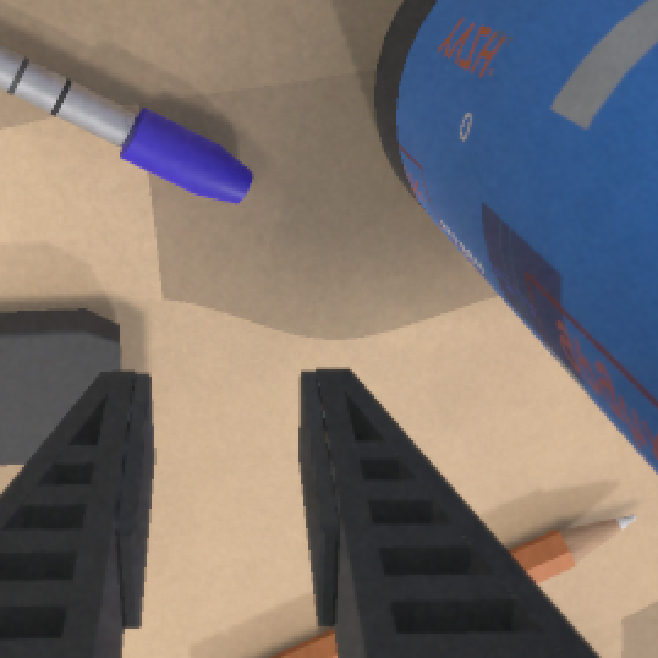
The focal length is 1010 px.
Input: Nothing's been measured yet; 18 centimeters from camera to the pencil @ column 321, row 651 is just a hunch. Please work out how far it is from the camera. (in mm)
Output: 215 millimeters
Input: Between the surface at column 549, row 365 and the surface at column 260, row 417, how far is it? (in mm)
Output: 57 millimeters
